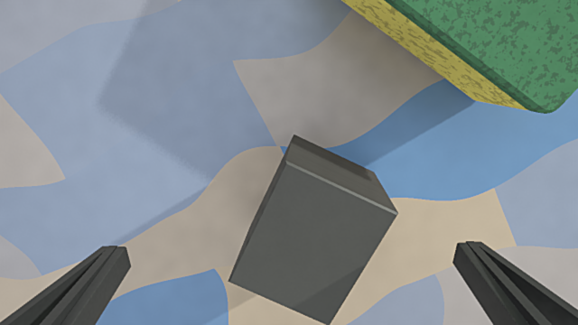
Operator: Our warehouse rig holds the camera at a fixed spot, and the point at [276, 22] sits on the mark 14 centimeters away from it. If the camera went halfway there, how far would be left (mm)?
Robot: 70
